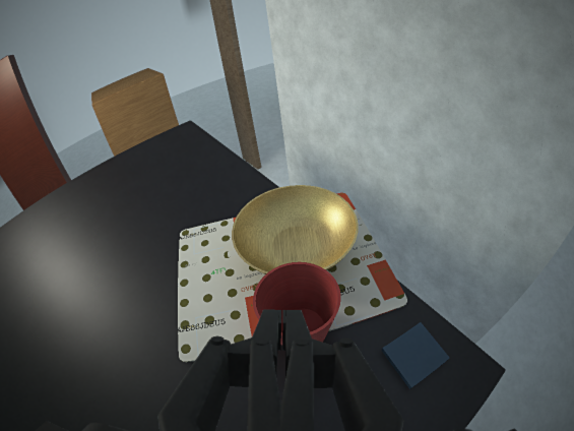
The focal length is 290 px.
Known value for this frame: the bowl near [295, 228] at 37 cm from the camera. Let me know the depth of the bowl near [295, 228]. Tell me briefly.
The camera is separated from the bowl near [295, 228] by 37 cm.
